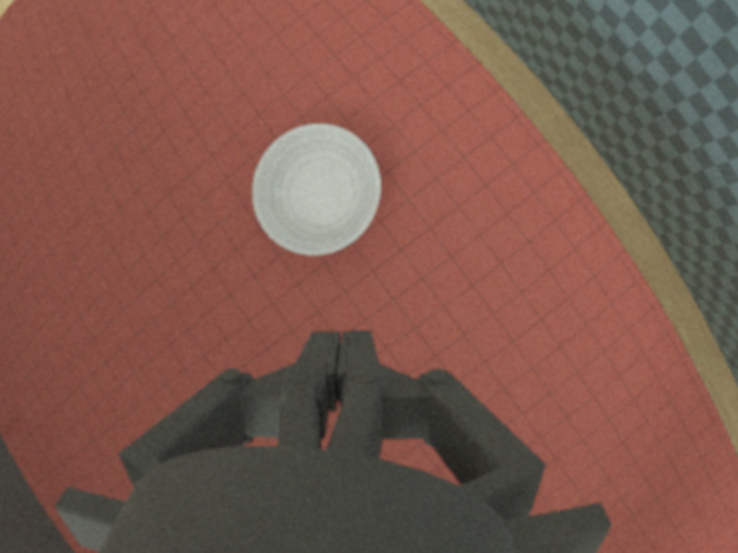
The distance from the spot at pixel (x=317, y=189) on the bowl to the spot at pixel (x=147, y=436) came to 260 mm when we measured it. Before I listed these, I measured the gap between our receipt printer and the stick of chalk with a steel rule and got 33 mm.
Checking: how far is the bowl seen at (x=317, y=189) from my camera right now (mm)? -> 314
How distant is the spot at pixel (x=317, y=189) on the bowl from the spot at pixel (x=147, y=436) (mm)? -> 260
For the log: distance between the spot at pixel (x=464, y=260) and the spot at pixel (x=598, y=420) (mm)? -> 166
